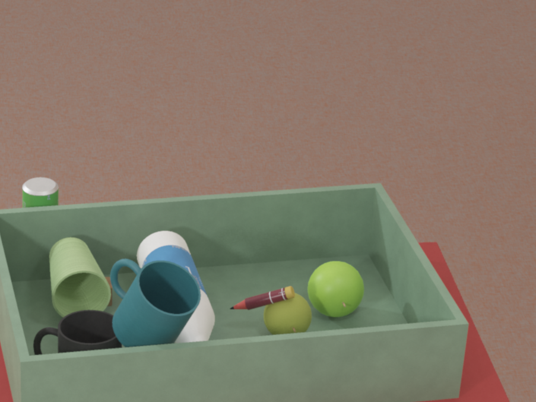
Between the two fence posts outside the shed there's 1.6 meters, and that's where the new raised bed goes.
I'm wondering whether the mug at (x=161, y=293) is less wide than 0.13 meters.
yes
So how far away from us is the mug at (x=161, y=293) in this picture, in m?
2.45 meters
